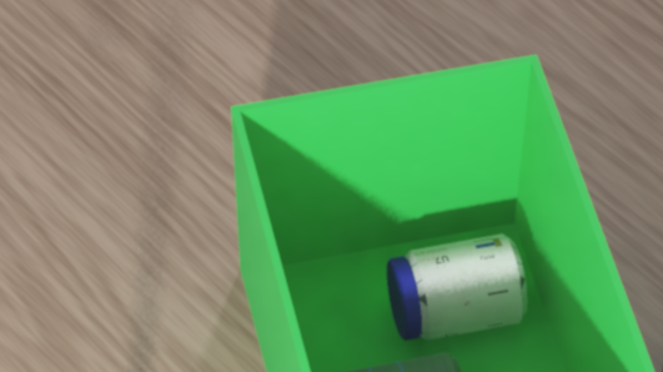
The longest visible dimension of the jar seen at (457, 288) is 0.12 m.
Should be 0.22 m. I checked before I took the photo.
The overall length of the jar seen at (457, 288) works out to 0.22 m.
